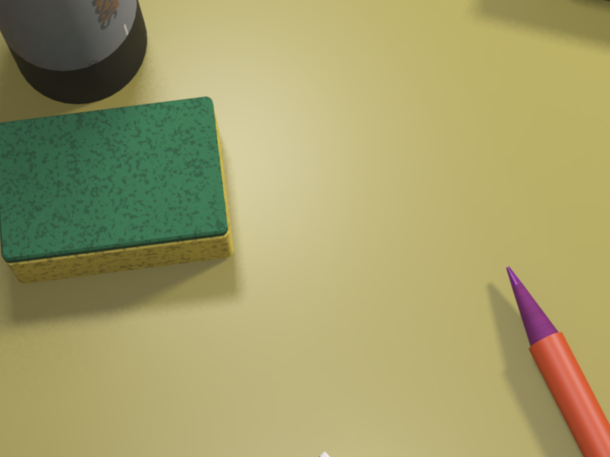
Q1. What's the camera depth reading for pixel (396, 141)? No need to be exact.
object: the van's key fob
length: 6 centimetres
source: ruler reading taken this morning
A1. Around 79 centimetres

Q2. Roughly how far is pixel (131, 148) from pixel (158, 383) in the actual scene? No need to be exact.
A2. Around 10 centimetres

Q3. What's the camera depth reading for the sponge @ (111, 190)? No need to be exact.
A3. Around 75 centimetres

